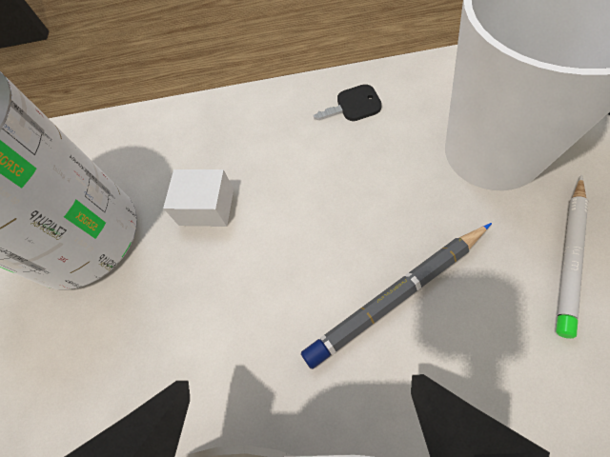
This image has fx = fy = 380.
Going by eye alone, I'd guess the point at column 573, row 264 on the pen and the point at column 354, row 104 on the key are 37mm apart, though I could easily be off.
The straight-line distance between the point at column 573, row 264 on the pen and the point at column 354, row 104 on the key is 164mm.
